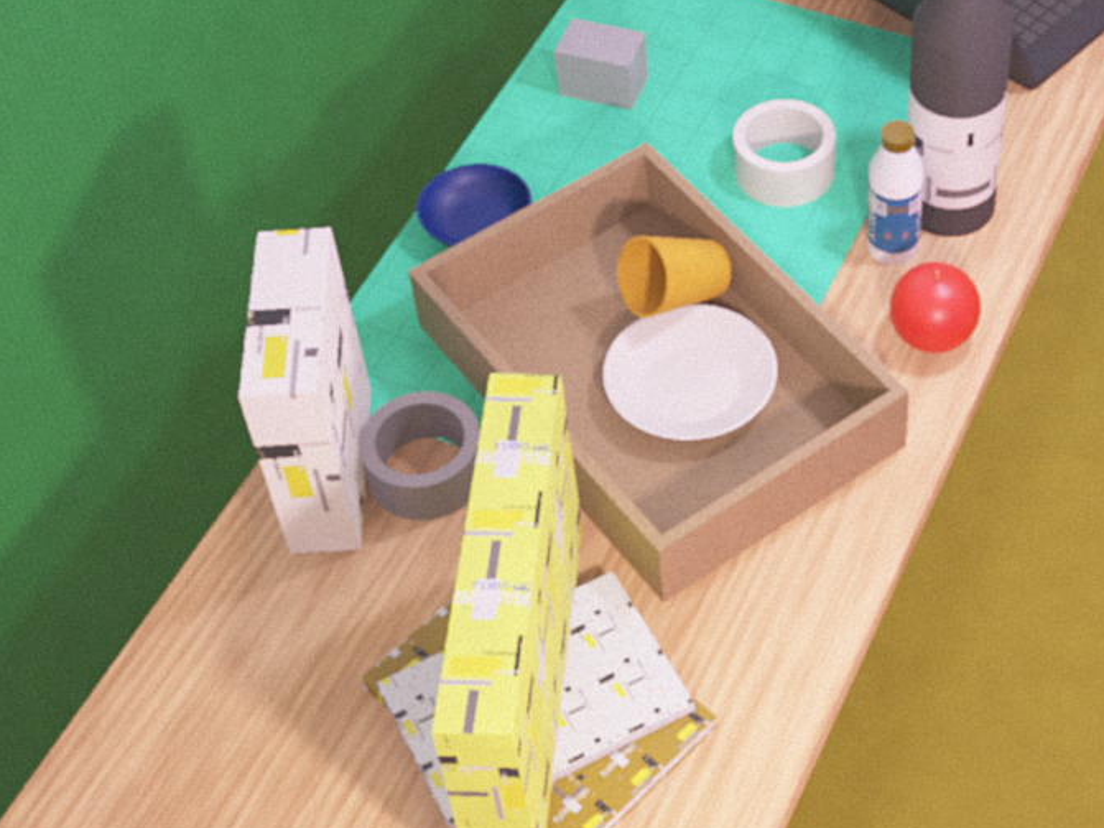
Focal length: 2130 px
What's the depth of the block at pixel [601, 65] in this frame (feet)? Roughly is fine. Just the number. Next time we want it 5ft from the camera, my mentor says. 7
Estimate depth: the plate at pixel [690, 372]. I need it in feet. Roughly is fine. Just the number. 6
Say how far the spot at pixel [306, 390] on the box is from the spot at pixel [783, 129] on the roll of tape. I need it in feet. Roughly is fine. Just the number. 2
